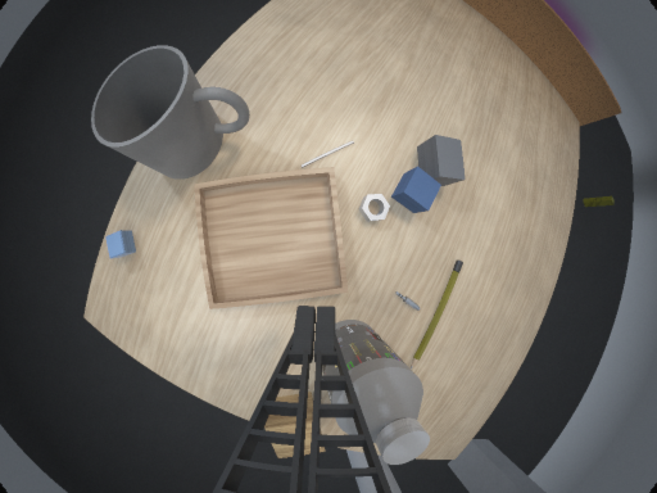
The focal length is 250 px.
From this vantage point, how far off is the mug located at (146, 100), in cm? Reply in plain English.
It's 16.5 centimetres away.

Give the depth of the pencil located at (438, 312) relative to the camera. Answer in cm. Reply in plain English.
That's 26.5 centimetres.

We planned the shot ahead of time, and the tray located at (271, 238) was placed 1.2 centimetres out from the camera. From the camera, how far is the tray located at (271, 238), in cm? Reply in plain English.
About 23.8 centimetres, going by the photo. Is 1.2 centimetres a typo?

